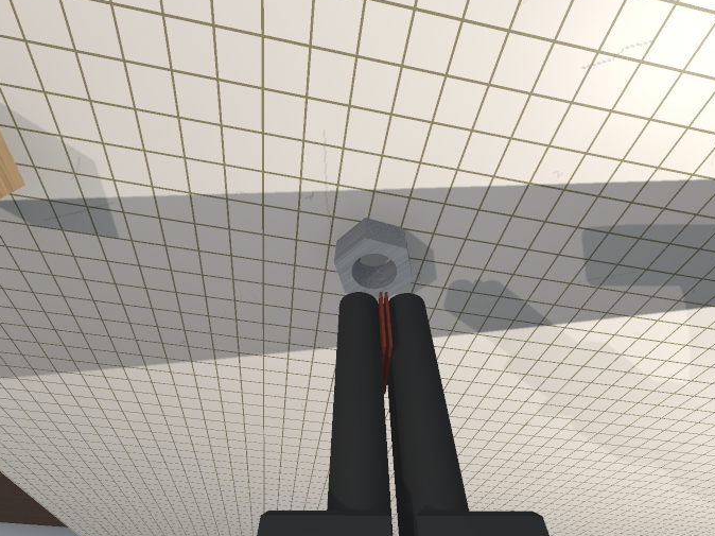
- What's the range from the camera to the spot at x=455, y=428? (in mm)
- 270 millimetres
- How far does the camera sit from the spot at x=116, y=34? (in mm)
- 114 millimetres
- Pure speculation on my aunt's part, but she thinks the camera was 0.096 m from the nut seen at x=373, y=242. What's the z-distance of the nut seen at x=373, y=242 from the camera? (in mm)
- 141 millimetres
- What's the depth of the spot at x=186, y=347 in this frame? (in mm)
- 215 millimetres
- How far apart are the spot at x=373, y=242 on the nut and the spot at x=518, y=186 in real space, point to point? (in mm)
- 65 millimetres
